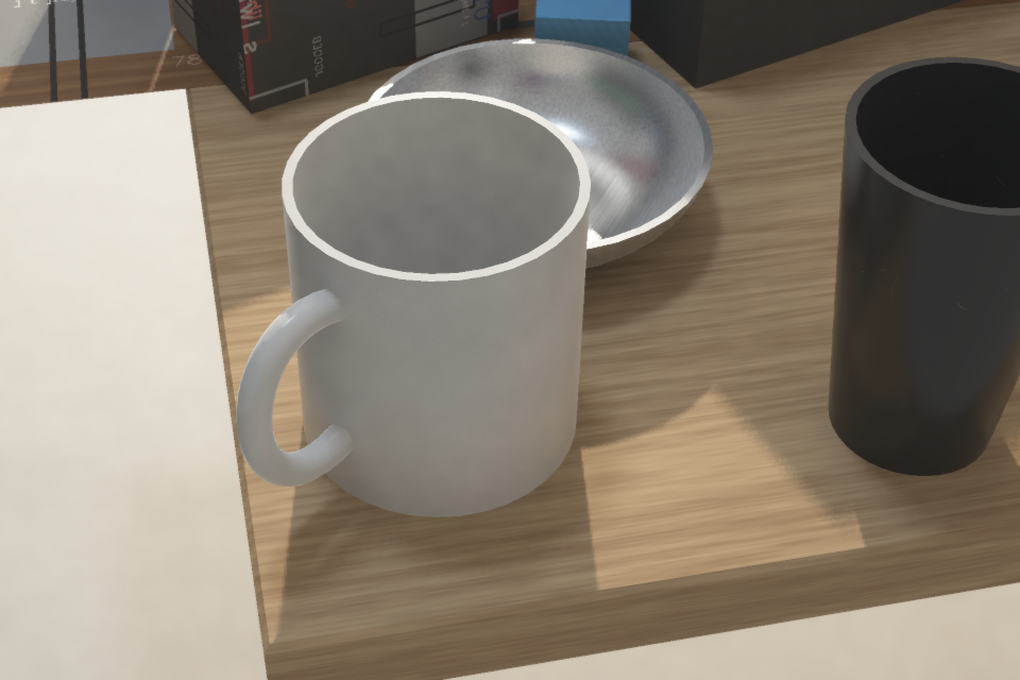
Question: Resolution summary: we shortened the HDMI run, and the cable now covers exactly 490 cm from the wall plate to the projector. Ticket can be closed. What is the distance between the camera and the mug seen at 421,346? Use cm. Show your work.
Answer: True span ≈ 8.7 cm
Edge pixels: (289, 272), (581, 333)
Apparent span = sqrt((581 - 289)^2 + (333 - 272)^2) = 298 px
Focal length ≈ 1730 px
Depth = focal length * true span / apparent span = 1730 * 8.7 / 298 = 50.5 cm
